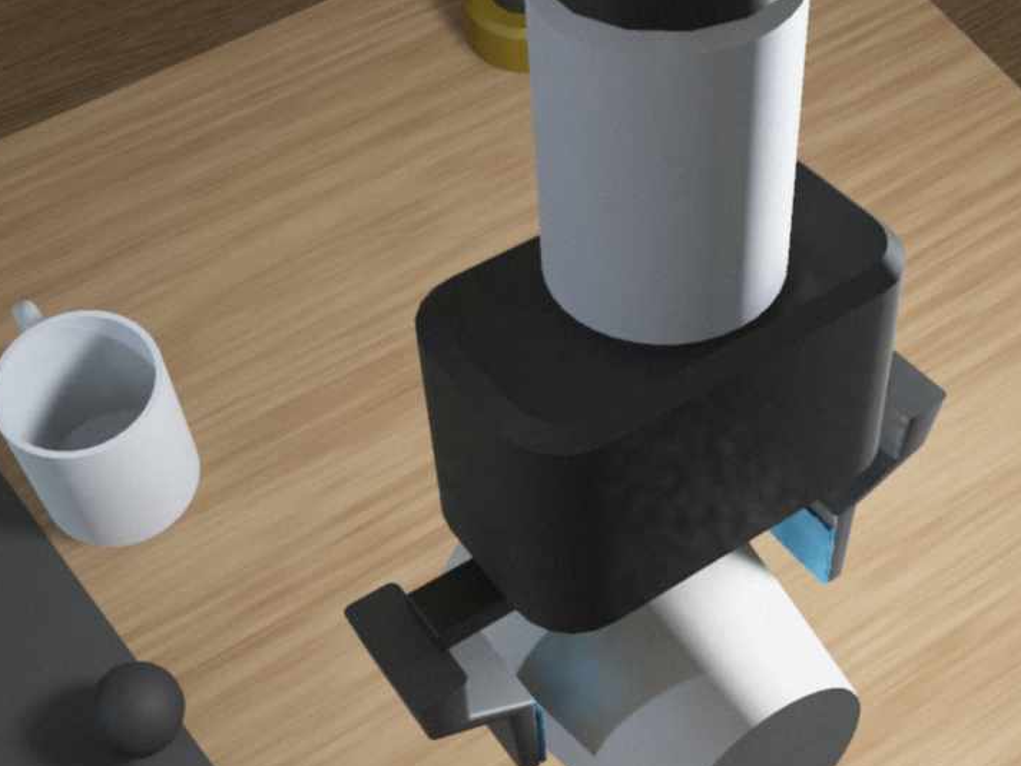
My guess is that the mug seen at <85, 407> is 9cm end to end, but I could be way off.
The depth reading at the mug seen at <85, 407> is 72.8cm.
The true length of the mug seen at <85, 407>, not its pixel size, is 10.9cm.
